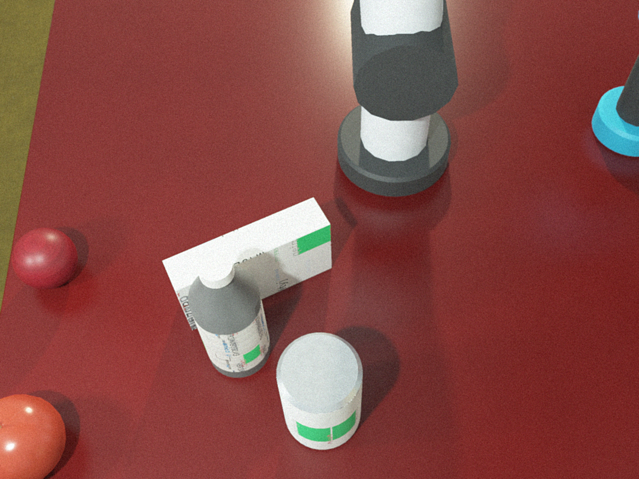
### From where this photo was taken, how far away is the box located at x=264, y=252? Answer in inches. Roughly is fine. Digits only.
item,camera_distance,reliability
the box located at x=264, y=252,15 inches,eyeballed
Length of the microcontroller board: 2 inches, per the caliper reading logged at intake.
27

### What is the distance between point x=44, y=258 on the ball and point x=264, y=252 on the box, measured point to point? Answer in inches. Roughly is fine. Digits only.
9

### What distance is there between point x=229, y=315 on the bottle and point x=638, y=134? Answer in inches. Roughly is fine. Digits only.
21

